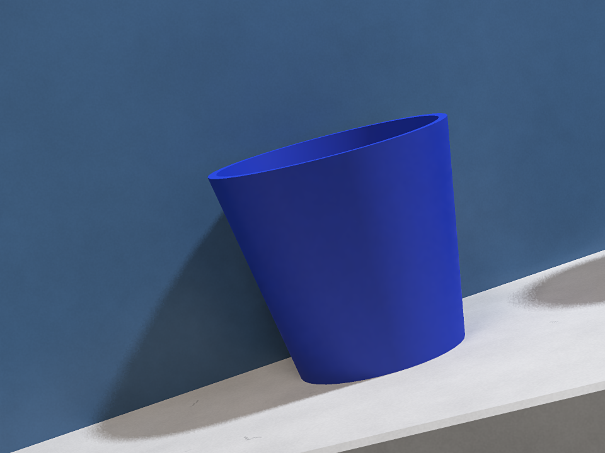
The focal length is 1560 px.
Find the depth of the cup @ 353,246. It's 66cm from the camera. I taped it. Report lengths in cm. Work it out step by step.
Distance from the camera ≈ 66.0 cm (given)
No estimate is needed, so the answer is 66.0 cm.
